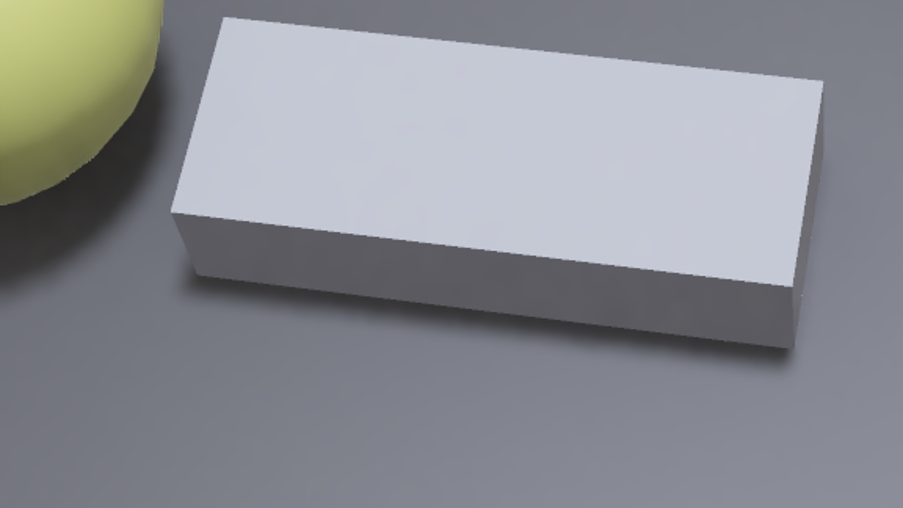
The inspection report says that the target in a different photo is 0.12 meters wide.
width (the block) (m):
0.05
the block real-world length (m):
0.11
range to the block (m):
0.49
